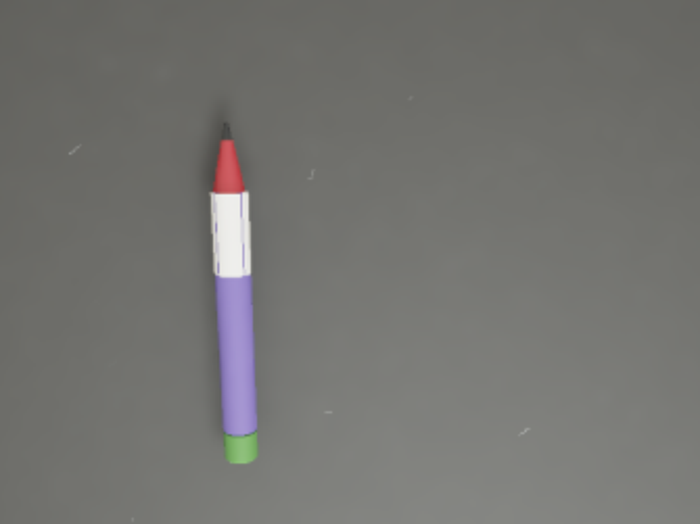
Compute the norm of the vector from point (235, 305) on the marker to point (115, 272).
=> 0.048 m
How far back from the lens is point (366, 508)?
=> 0.327 m or so.
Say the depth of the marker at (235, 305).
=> Depth: 0.292 m.
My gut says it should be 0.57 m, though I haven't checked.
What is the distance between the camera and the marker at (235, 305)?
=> The depth is 0.292 m.
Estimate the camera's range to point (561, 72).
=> Close to 0.289 m.
